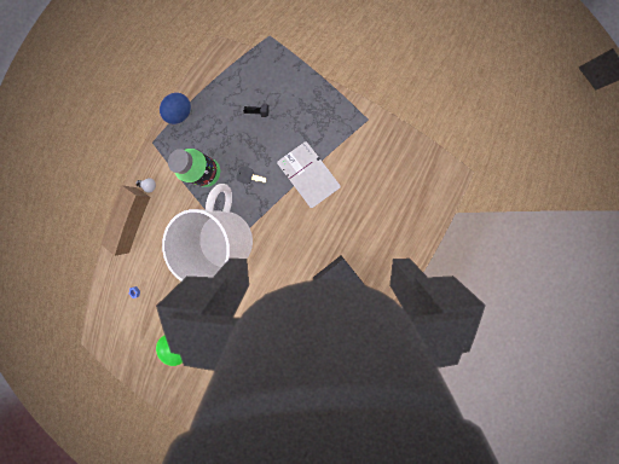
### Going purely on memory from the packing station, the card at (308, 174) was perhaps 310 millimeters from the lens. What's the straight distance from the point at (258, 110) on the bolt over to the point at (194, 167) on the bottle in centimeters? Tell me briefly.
Approximately 13.3 cm.

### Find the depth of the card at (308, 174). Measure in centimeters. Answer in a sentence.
Its depth is about 36.9 cm.

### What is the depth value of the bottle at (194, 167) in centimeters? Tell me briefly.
About 29.8 cm.

